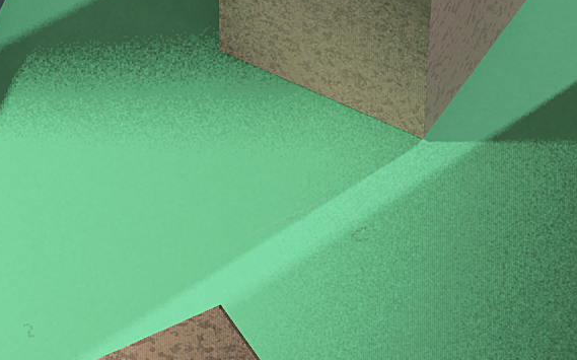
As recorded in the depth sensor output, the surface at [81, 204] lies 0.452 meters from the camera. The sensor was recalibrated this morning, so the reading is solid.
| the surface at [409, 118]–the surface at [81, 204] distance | 0.048 meters |
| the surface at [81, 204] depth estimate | 0.452 meters |
